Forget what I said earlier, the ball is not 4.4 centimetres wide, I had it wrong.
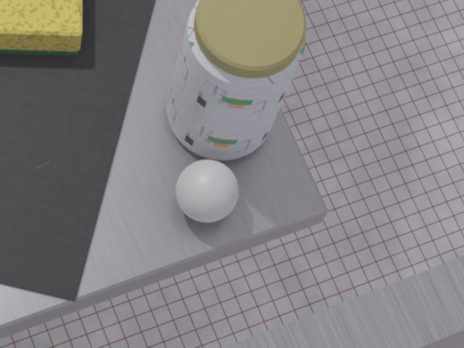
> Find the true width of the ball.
4.2 centimetres
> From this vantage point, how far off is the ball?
96.9 centimetres
